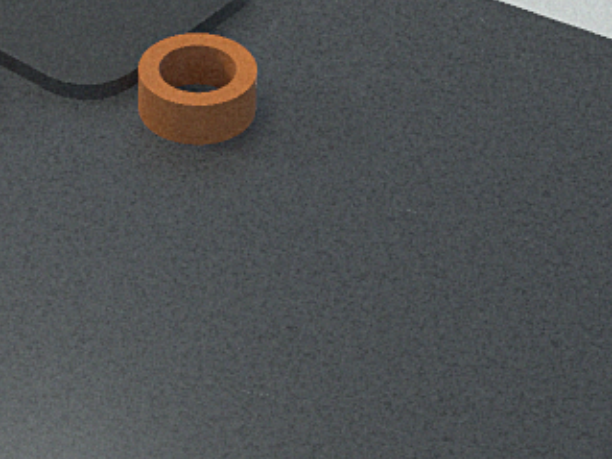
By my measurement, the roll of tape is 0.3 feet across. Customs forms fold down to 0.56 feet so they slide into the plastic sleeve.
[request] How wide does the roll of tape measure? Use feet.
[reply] 0.3
